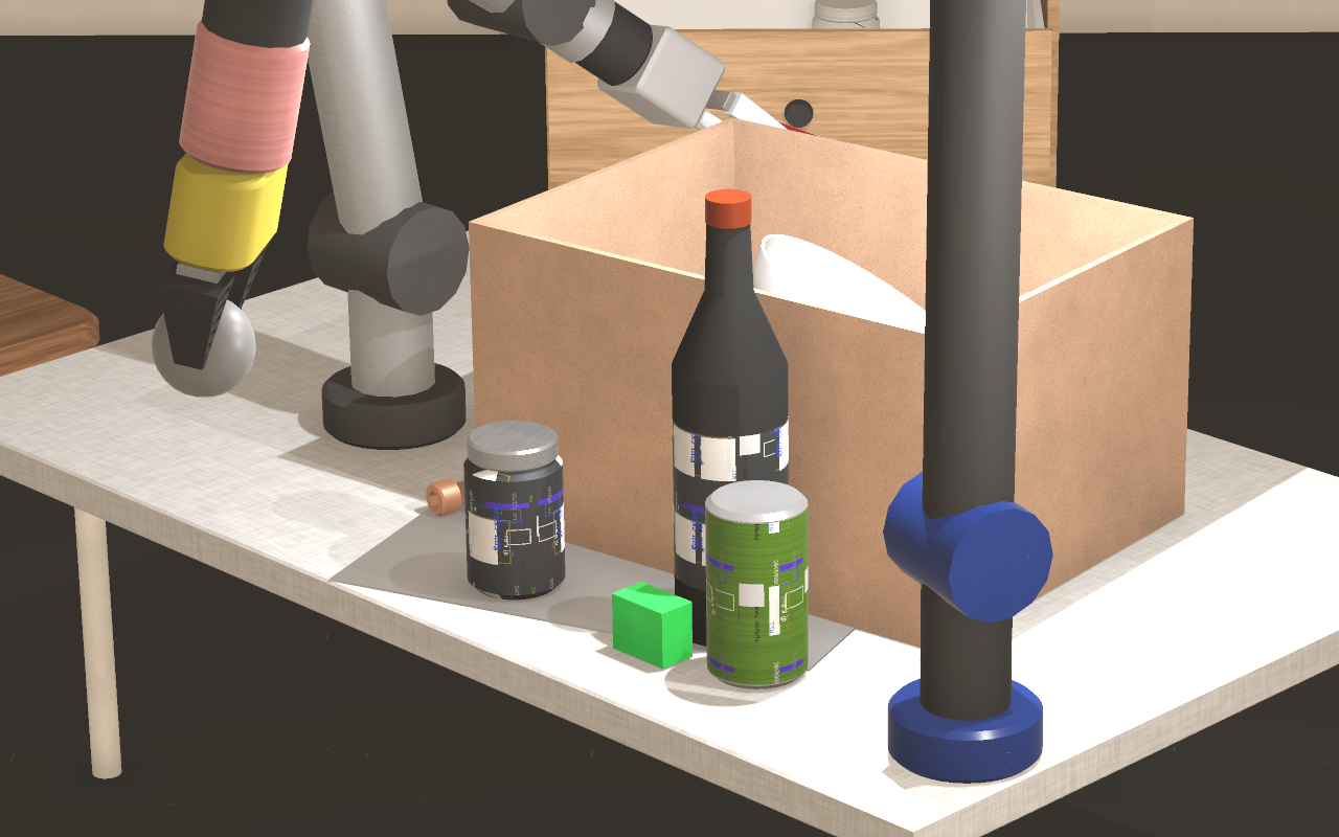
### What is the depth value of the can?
2.77 m

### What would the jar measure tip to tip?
0.12 m

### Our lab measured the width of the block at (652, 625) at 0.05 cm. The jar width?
0.07 m

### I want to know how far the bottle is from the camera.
2.8 m

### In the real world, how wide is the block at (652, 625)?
I think there's been a mix-up: it looks like 0.05 m, not 0.05 cm.

